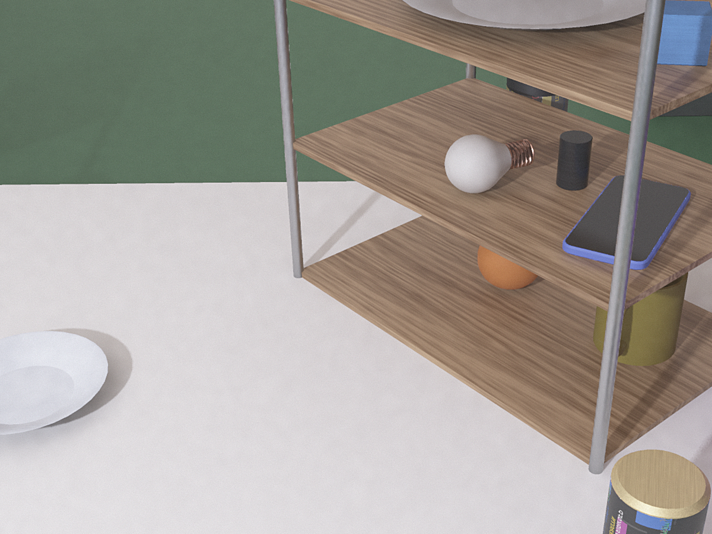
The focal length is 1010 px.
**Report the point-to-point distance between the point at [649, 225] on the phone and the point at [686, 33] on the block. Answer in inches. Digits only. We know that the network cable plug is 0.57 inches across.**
7.1

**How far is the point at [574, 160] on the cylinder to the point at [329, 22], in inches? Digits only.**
152.9

